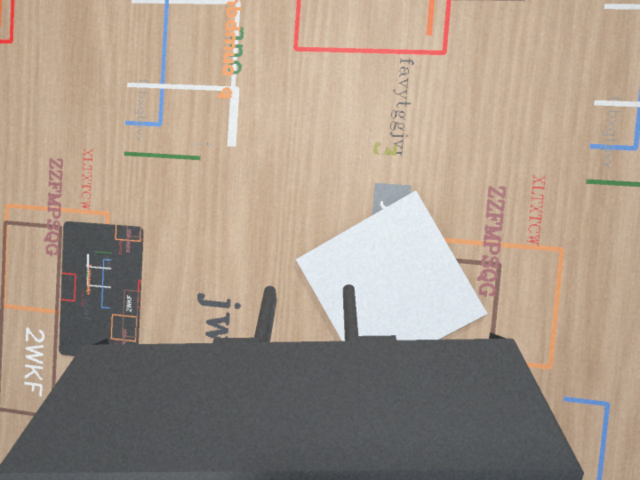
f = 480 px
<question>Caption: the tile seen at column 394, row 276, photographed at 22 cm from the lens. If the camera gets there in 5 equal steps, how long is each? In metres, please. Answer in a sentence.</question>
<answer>That comes to 0.044 m.</answer>
